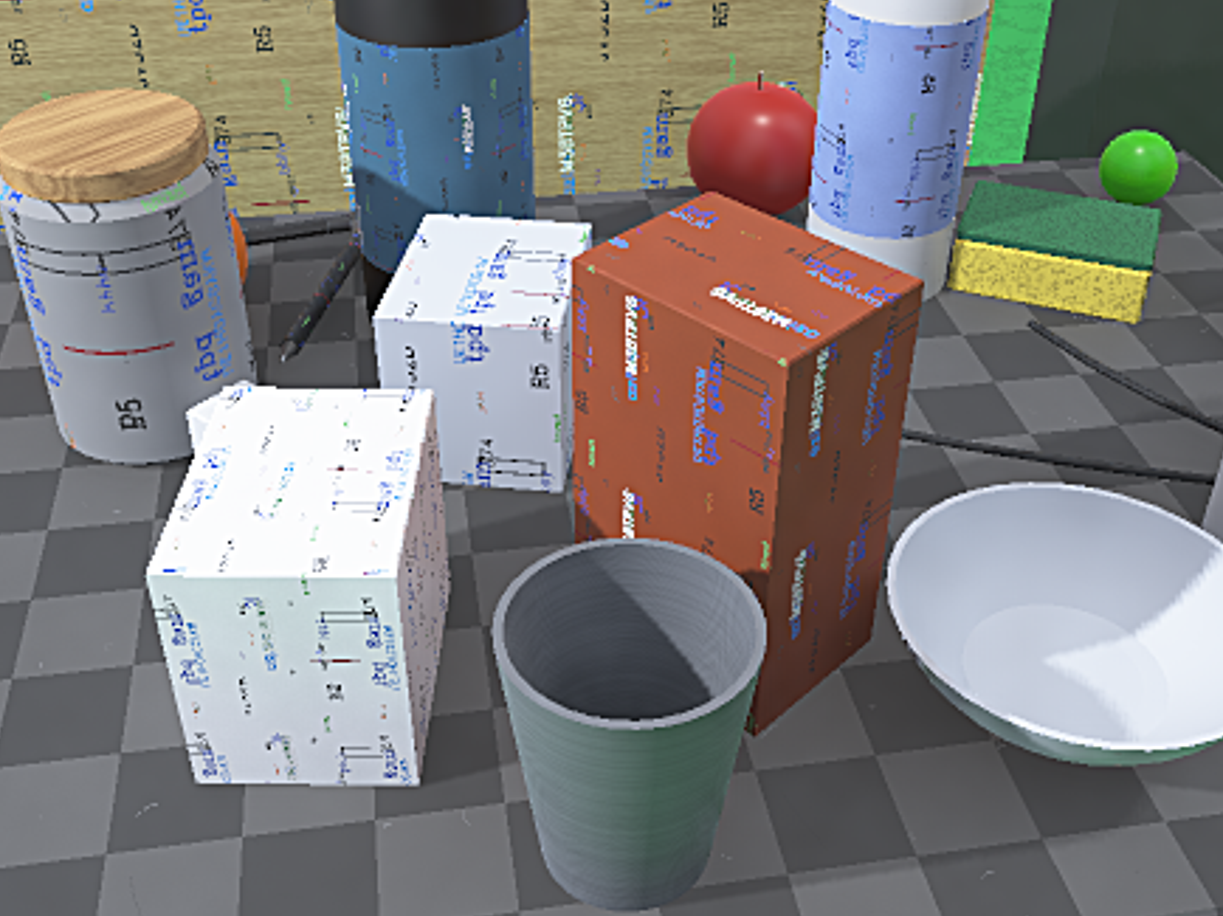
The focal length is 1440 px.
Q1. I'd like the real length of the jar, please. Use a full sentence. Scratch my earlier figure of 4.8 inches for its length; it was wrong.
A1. The overall length of the jar works out to 6.2 inches.

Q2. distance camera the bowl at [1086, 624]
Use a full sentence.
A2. The distance from the camera to the bowl at [1086, 624] is 21.6 inches.

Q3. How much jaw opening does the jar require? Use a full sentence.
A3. Measured across, the jar comes to 3.4 inches.

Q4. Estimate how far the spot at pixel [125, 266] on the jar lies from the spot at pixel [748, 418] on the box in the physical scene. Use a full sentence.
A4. The distance from the spot at pixel [748, 418] on the box to the spot at pixel [125, 266] on the jar is 10.9 inches.

